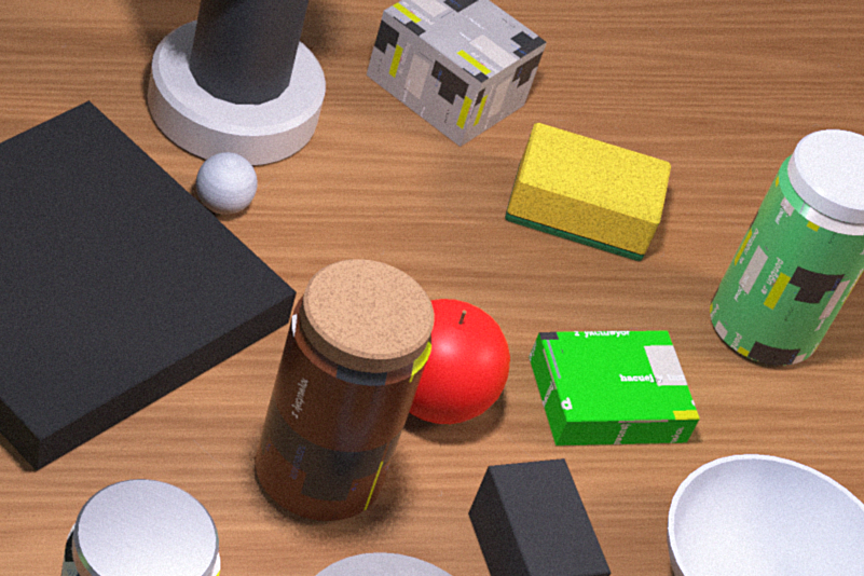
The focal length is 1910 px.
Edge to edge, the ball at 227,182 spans 38 mm.
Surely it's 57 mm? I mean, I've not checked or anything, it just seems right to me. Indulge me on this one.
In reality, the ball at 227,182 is 38 mm wide.
